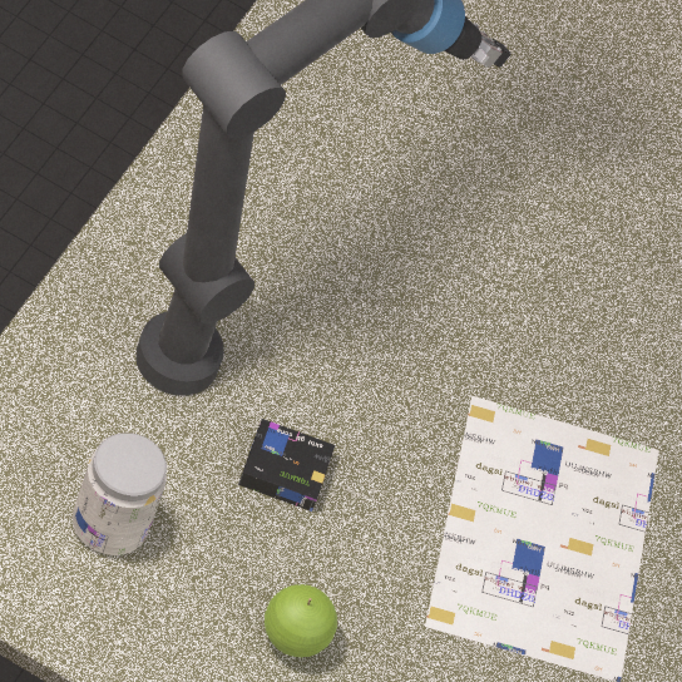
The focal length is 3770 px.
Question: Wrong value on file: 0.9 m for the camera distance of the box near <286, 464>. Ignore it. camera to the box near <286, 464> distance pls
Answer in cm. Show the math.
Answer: Actual size ≈ 8.2 cm
Opposite edges: (249, 451), (323, 478)
Size in the image = √((323 - 249)² + (478 - 451)²) = 79 px
Depth = focal length × actual size / size in the image = 3770 × 8.2 / 79 = 391.3 cm
